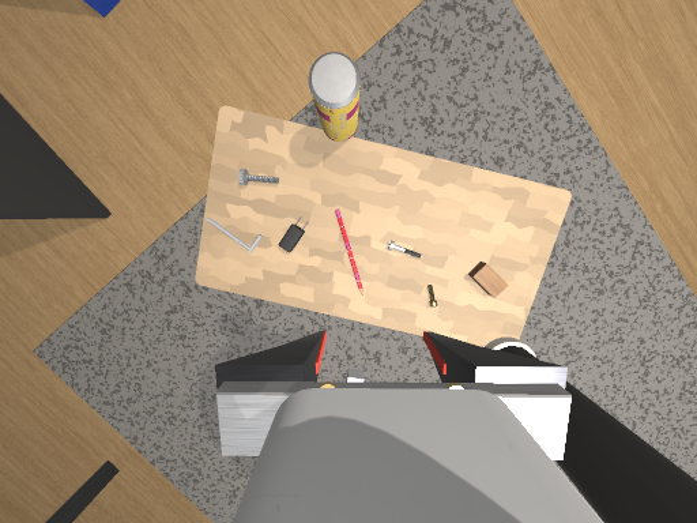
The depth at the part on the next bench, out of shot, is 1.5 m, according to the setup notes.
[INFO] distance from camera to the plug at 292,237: 0.41 m.
